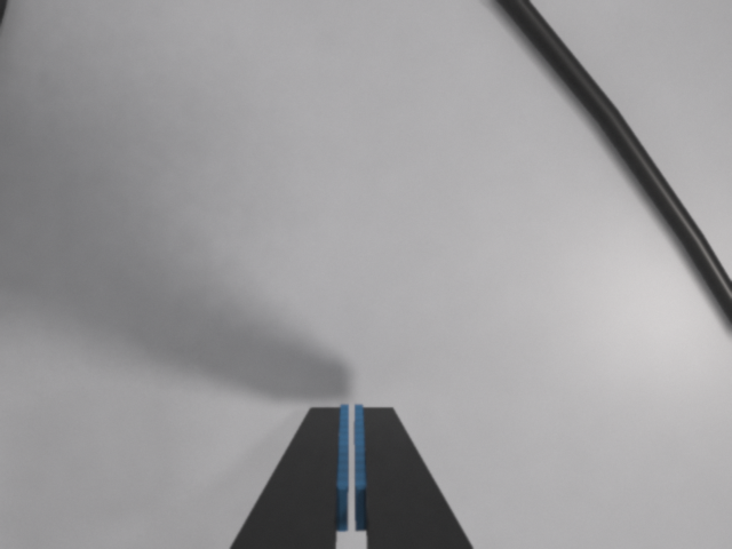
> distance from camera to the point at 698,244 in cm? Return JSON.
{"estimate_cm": 12.1}
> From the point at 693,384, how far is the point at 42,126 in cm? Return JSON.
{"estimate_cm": 15.2}
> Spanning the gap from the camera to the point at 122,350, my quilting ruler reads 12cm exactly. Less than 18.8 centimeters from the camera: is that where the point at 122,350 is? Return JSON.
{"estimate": true}
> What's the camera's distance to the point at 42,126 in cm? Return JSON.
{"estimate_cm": 10.9}
